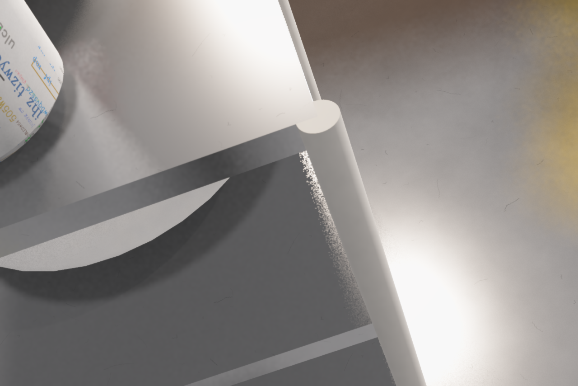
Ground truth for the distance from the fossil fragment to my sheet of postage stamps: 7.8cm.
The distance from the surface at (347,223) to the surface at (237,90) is 6.4cm.
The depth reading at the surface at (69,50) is 32cm.
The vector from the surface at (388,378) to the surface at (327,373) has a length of 4cm.
